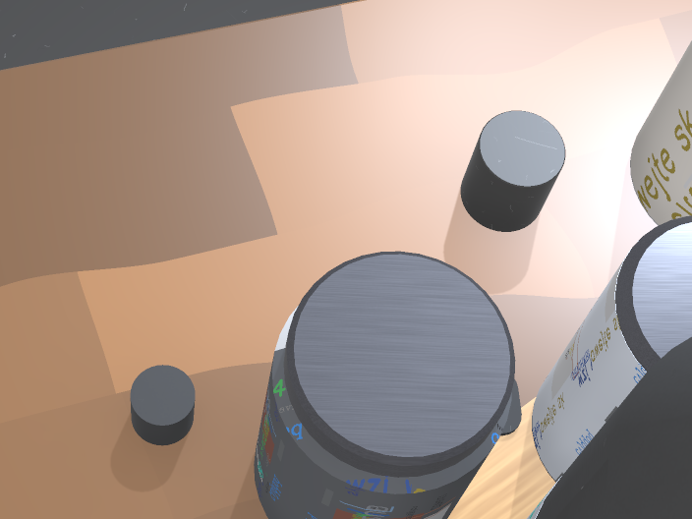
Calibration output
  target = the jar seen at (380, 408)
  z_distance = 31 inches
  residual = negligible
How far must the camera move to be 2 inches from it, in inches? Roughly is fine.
29 inches
